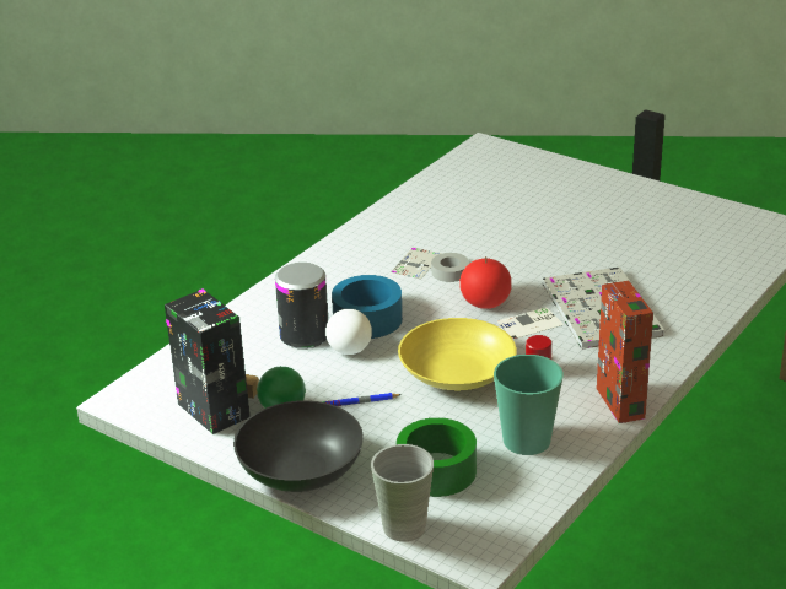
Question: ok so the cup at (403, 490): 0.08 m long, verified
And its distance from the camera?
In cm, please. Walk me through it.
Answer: Real size ≈ 8.0 cm (given)
Edge pixels: (402, 444), (402, 540)
Apparent size = 540 − 444 = 96 px
Focal length ≈ 1430 px
Distance = focal length × real size / apparent size = 1430 × 8.0 / 96 = 119.2 cm
